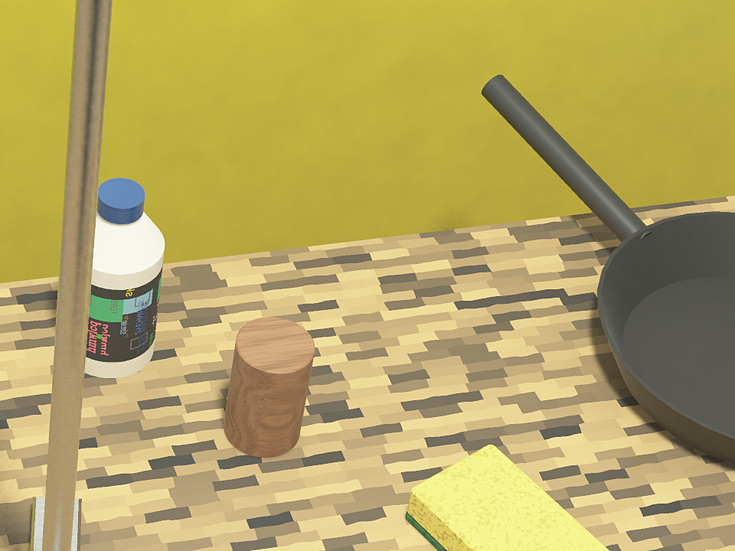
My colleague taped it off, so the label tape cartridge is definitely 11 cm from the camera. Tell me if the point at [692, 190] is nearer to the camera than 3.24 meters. yes
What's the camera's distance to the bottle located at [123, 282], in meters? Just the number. 1.32
